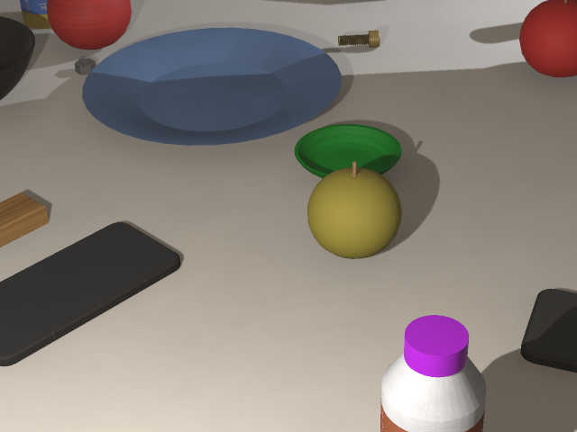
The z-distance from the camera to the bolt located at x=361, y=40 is 102.3 cm.
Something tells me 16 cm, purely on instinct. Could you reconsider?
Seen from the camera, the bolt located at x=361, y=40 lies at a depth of 102.3 cm.
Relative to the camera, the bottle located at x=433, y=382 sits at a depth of 52.4 cm.
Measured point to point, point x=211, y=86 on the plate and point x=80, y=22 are 13.7 cm apart.
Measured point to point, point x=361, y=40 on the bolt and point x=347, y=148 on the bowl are 18.9 cm apart.
